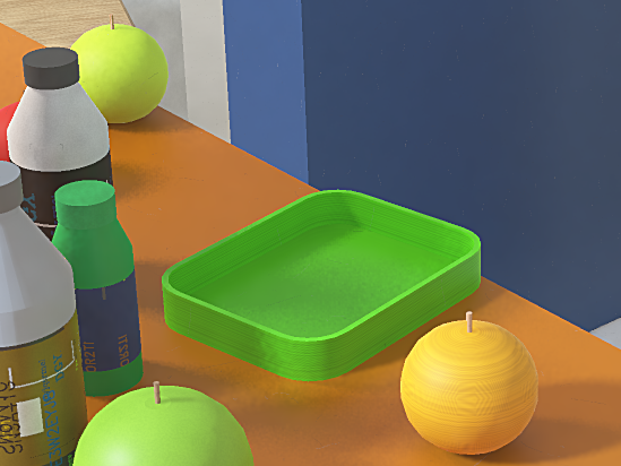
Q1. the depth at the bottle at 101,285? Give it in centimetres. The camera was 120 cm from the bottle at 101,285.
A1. 120 cm

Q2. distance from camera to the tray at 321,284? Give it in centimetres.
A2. About 135 cm

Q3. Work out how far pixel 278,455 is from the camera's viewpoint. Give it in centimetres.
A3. About 117 cm

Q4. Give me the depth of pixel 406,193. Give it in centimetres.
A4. About 298 cm

